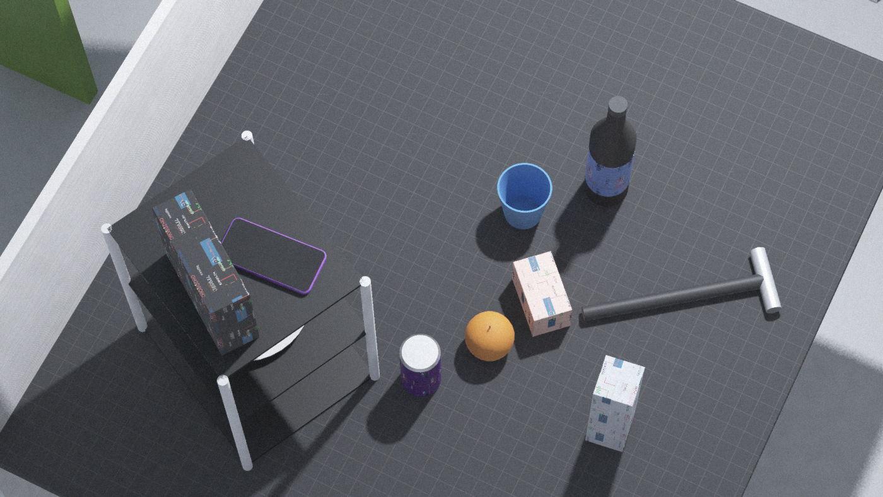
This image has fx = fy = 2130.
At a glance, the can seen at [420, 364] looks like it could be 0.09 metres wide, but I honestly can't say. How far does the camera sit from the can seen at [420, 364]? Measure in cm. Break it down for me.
Actual size: about 6.4 cm
Opposite edges: (400, 365), (440, 364)
Size in pixels = sqrt((440 - 400)^2 + (365 - 364)^2) = 40 px
Depth = focal length * actual size / size in pixels = 2130 * 6.4 / 40 = 340.8 cm
